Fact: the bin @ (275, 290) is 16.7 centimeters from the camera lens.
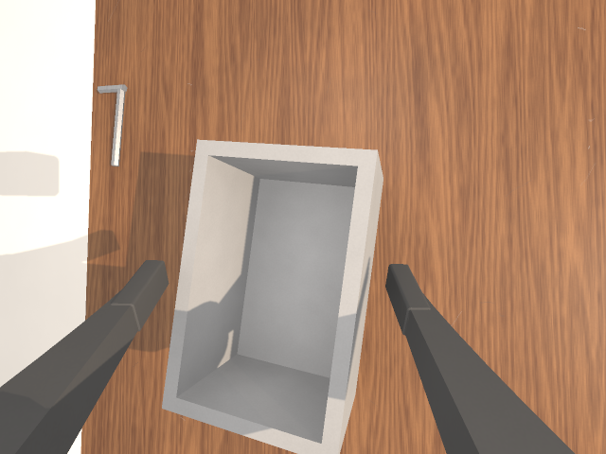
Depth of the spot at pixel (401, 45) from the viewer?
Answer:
around 15.7 centimeters
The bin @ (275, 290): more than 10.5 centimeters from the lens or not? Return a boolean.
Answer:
true
